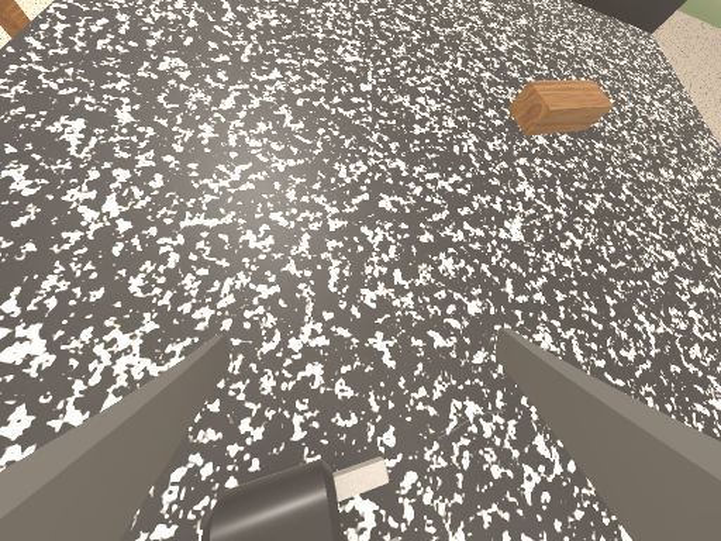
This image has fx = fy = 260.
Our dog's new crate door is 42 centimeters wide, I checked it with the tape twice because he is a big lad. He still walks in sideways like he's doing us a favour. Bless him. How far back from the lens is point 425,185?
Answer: 15 centimeters.
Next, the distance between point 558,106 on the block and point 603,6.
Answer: 32.1 centimeters.
